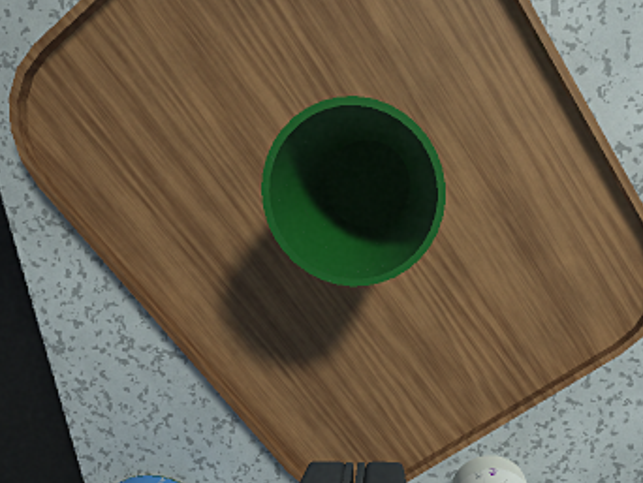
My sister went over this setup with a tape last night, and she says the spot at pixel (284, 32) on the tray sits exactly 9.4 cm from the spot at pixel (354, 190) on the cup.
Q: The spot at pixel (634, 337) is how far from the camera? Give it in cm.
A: approx. 32.8 centimeters
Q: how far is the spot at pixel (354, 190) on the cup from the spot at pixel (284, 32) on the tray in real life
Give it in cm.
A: 9.4 centimeters
